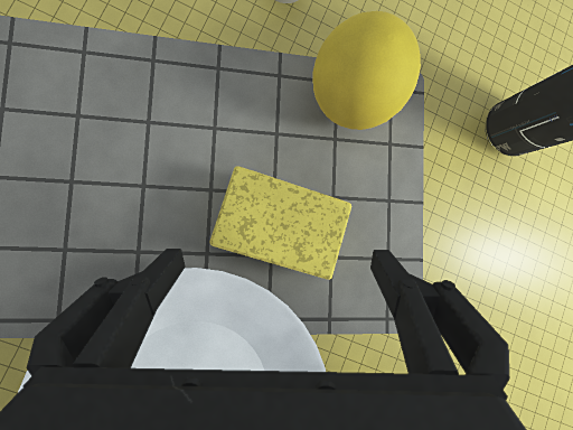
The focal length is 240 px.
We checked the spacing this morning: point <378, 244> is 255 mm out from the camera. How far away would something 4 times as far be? 1020 mm
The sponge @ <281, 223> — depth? 205 mm
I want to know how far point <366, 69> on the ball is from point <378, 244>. 162 mm
